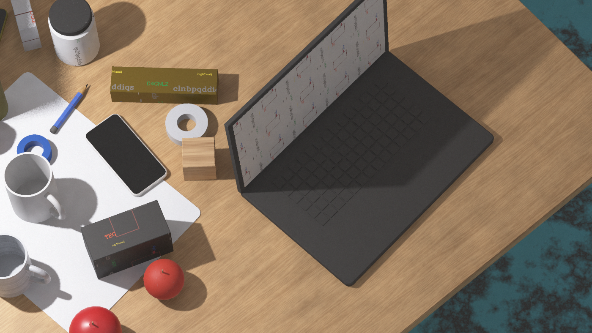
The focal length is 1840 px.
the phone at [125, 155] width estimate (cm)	7
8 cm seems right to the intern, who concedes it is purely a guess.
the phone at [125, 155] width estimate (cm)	7
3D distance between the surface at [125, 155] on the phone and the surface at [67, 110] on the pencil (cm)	13
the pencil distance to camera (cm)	303
